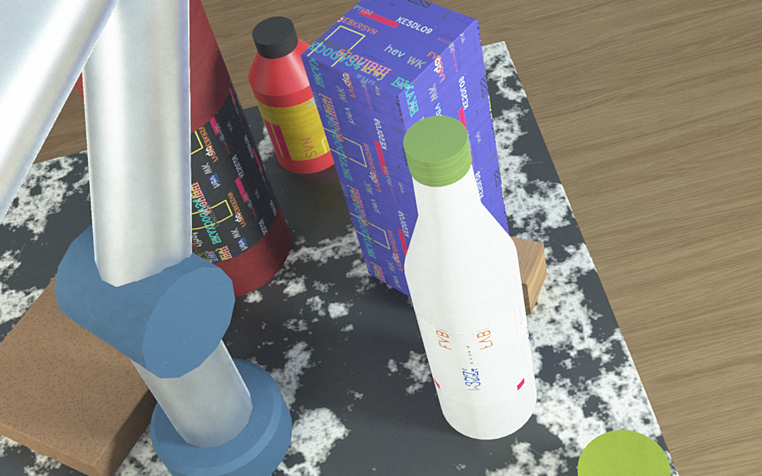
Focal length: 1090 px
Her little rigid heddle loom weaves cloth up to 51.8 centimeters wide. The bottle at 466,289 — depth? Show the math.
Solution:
Physical size ≈ 5.8 cm
Opposite edges: (408, 285), (518, 269)
Apparent size = √((518 - 408)² + (285 - 269)²) = 111 px
Depth = focal length × physical size / apparent size = 1090 × 5.8 / 111 = 57.0 cm
